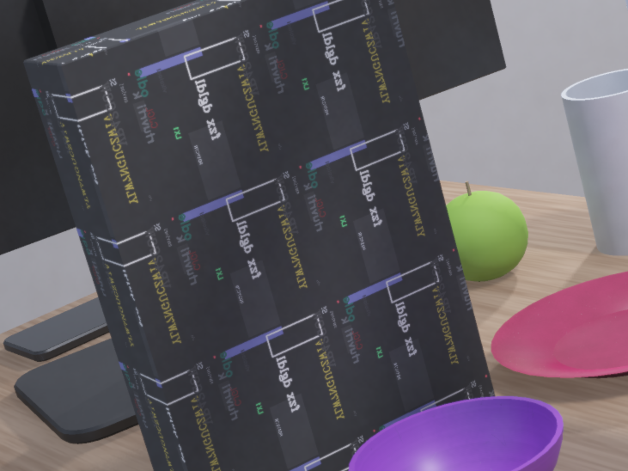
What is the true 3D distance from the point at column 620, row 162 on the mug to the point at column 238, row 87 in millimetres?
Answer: 368 mm
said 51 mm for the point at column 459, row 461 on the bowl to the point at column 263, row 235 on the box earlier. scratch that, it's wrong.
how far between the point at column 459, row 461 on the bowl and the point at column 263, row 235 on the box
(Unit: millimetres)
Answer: 159 mm
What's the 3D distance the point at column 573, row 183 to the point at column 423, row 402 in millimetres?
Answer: 2691 mm
